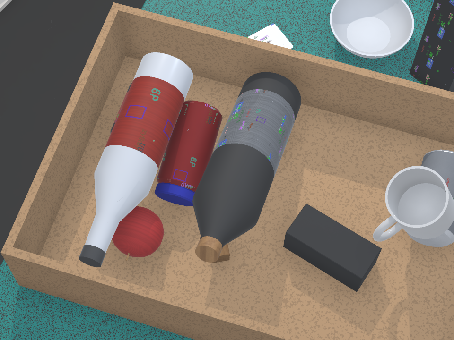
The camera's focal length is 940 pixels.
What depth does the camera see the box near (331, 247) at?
1.24 metres
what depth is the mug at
1.25 metres
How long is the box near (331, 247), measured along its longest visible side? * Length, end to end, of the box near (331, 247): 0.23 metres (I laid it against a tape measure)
0.23 metres
